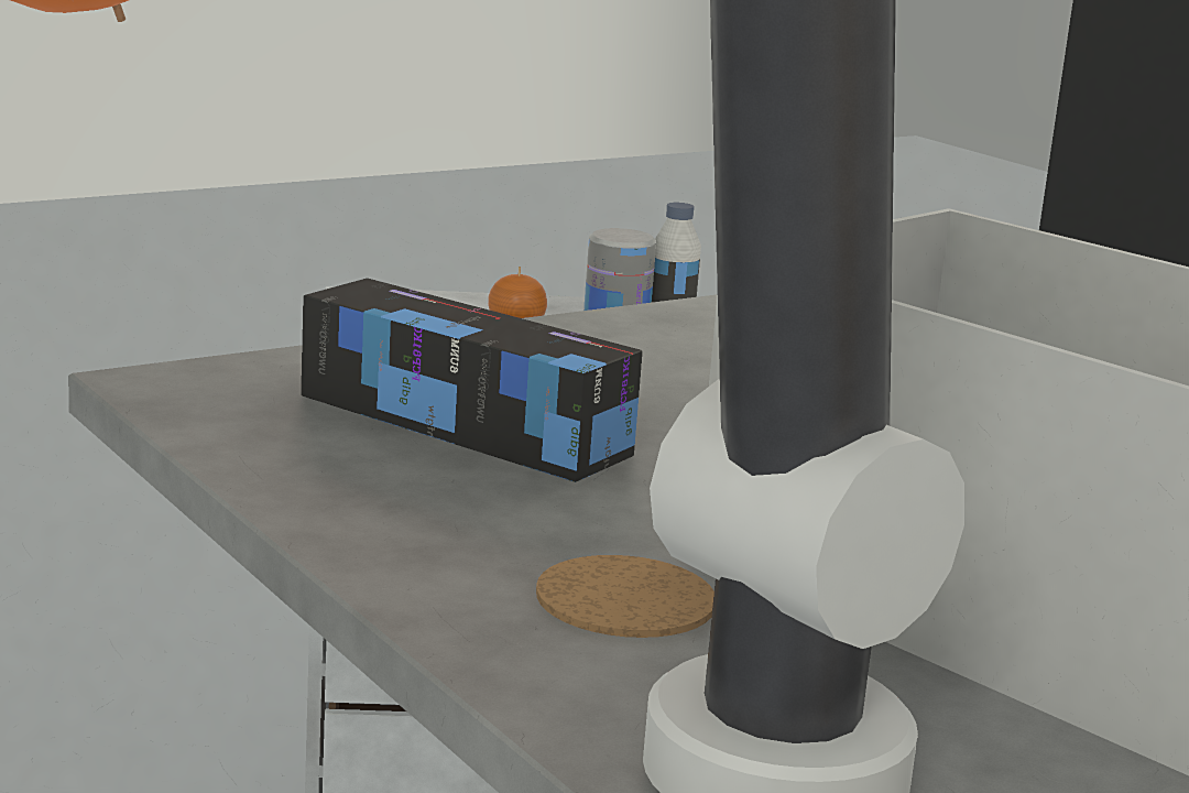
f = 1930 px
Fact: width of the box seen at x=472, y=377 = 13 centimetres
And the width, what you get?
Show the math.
Real size ≈ 13.0 cm (from the question)
No estimate is needed, so the answer is 13.0 cm.
